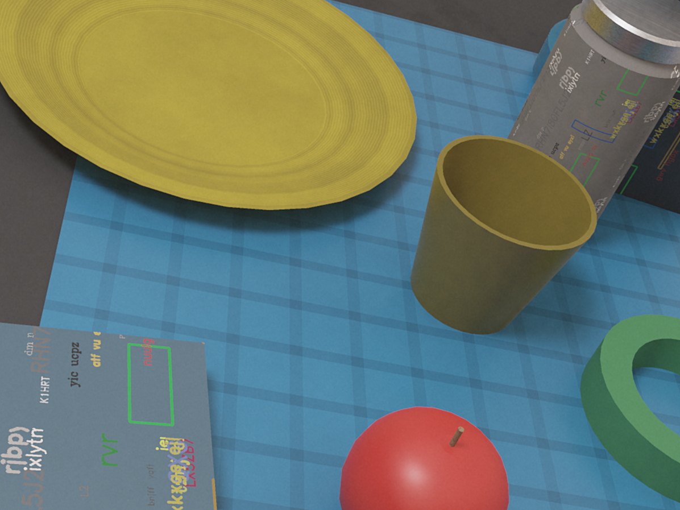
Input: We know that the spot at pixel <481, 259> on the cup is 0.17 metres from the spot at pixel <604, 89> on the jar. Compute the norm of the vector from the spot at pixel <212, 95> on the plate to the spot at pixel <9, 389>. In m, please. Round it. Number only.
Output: 0.38
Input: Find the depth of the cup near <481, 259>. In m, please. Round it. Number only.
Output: 0.77
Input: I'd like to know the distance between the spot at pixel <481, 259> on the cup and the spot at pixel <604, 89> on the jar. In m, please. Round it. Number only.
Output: 0.17
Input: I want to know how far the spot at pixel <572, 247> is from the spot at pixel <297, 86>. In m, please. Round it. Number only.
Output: 0.33
